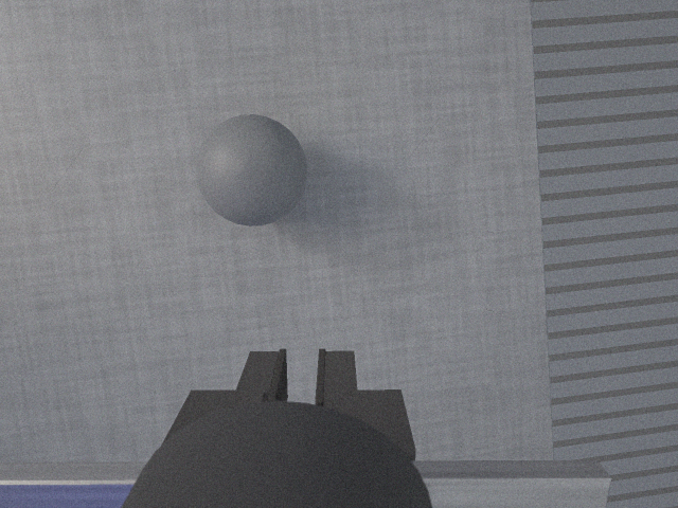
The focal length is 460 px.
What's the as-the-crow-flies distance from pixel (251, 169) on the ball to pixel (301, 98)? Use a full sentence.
The segment joining pixel (251, 169) on the ball and pixel (301, 98) has a length of 89 millimetres.
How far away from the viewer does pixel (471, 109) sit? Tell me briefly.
The z-distance from the camera to pixel (471, 109) is 323 millimetres.
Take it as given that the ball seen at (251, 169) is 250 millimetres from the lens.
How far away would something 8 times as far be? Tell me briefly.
That comes to 2000 millimetres.
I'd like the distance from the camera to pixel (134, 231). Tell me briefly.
Measured from the camera, pixel (134, 231) is 313 millimetres away.
